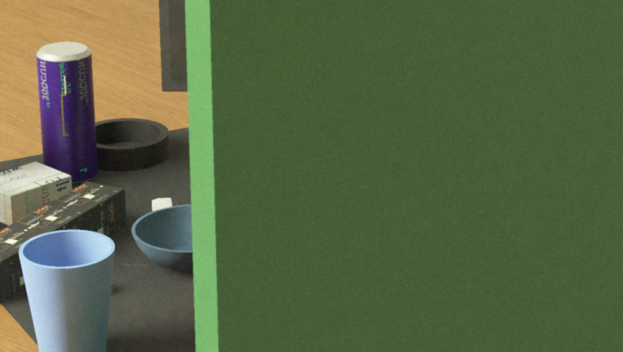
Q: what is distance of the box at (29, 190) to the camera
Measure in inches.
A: ~61.6in
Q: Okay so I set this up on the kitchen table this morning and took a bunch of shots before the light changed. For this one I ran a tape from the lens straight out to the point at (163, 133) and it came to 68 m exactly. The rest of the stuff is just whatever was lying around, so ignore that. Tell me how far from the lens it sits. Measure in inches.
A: About 68in, going by the photo. Is 68 m a typo?
